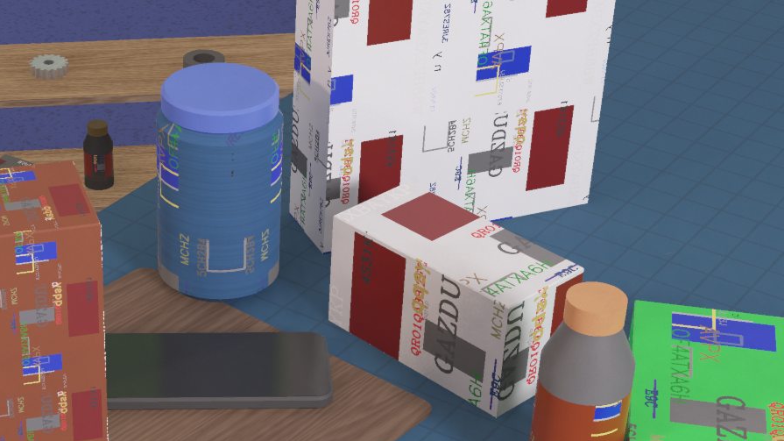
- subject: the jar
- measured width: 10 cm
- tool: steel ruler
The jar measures 10 cm across.
